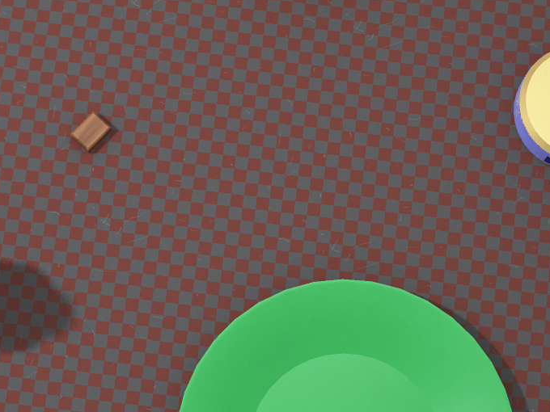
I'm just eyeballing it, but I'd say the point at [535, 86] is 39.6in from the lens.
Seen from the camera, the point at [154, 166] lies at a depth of 47.4in.
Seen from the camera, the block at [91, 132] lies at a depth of 47.1in.
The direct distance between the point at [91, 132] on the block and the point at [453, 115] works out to 10.2in.
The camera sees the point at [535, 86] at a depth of 46.5in.
